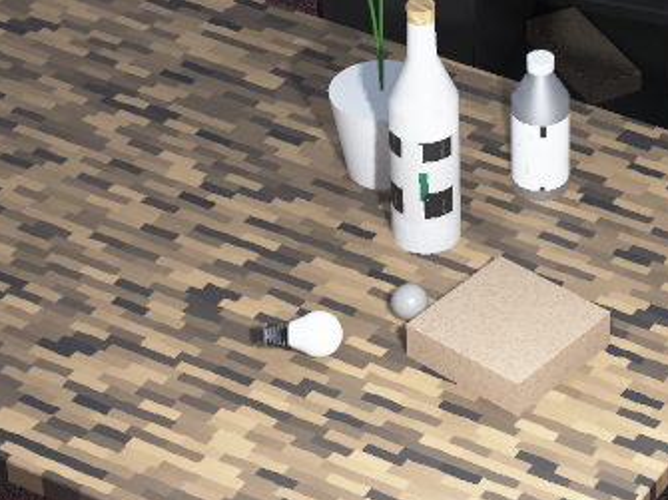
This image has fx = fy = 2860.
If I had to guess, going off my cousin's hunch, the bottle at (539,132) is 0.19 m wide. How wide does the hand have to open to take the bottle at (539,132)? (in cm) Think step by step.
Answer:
Depth ≈ 317.2 cm
Endpoints: (511, 125), (569, 125)
Span in pixels = 569 - 511 = 58 px
True span = depth × span in pixels / focal length = 317.2 × 58 / 2860 = 6.4 cm
